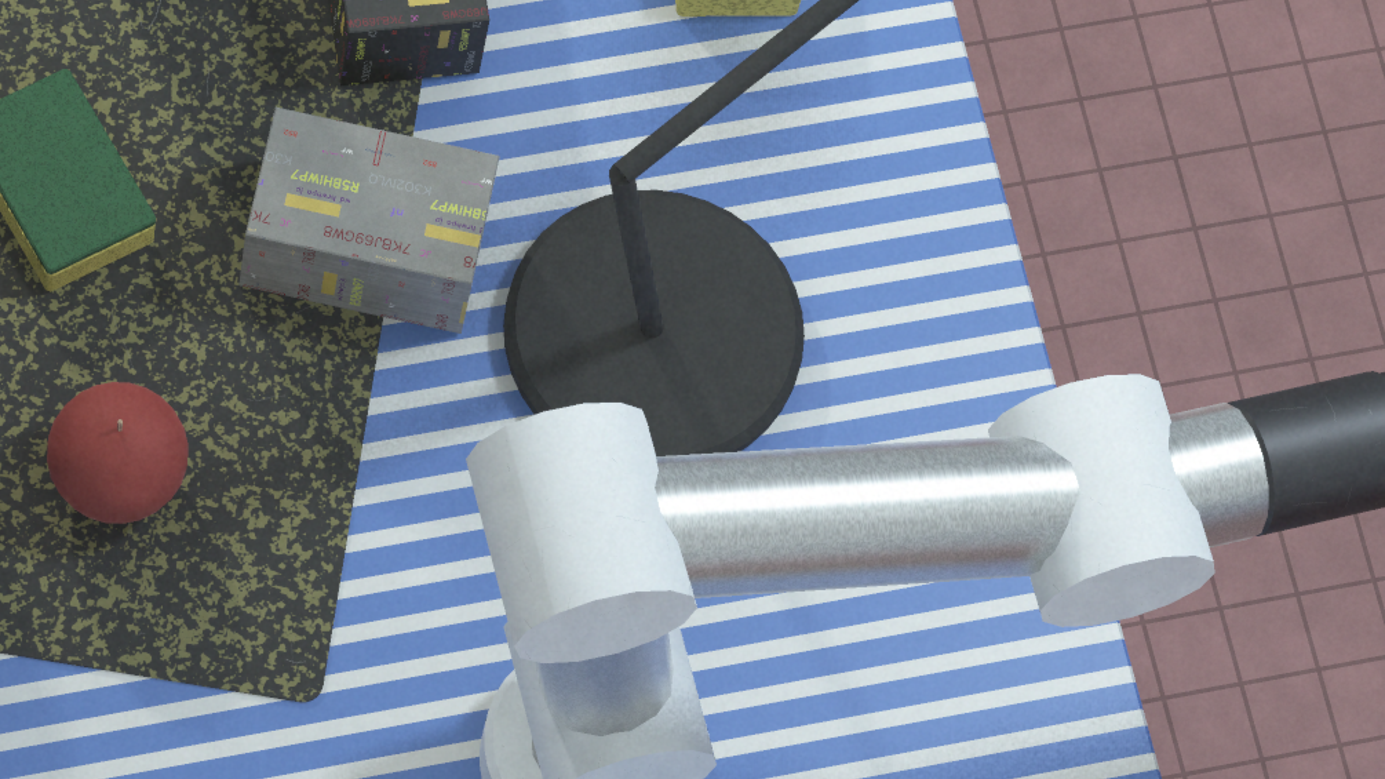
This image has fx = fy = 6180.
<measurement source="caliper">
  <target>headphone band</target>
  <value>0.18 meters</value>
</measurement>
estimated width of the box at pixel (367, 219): 0.12 meters
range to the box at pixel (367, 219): 3.12 meters
